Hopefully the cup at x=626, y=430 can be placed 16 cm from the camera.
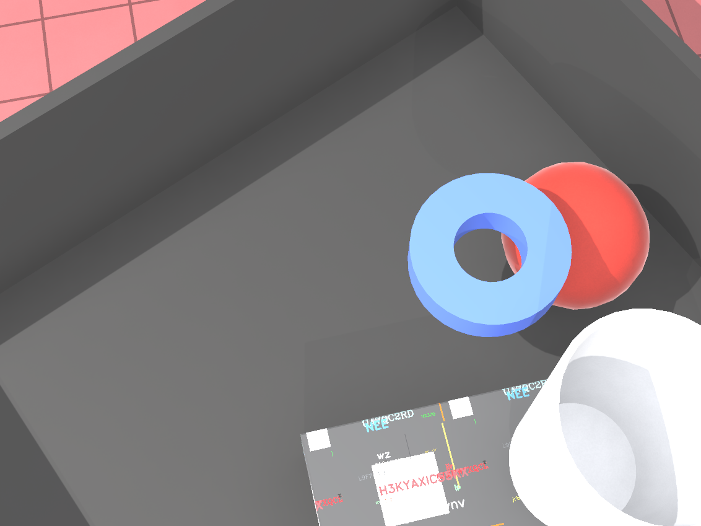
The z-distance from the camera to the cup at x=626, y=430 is 50 cm.
